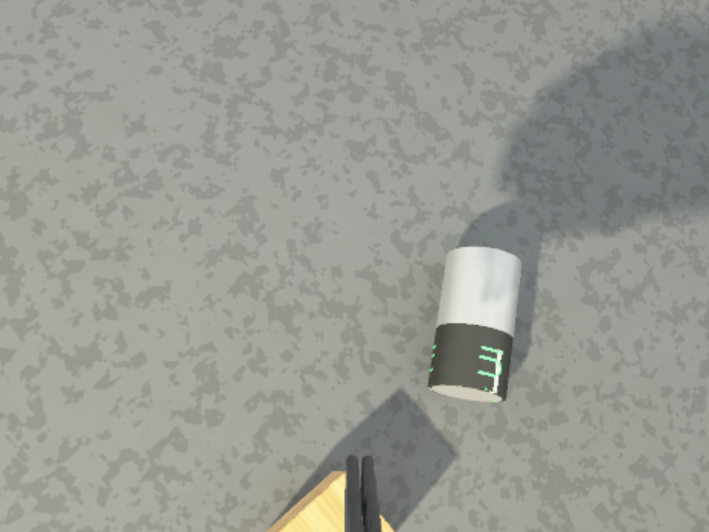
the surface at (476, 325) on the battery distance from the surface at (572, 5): 20 centimetres
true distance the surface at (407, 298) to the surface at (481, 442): 7 centimetres
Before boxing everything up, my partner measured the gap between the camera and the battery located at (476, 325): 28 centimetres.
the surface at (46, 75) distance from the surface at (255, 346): 16 centimetres
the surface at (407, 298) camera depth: 31 centimetres
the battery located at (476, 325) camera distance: 28 centimetres
